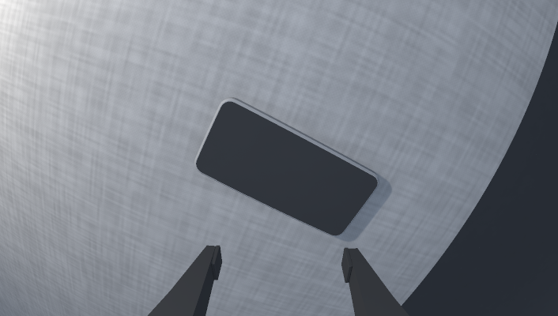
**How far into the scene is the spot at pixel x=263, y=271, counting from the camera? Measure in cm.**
28.4

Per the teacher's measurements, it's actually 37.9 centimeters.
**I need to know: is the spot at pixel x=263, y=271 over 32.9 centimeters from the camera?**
yes

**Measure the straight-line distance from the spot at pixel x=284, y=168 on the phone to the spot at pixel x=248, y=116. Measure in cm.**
6.5

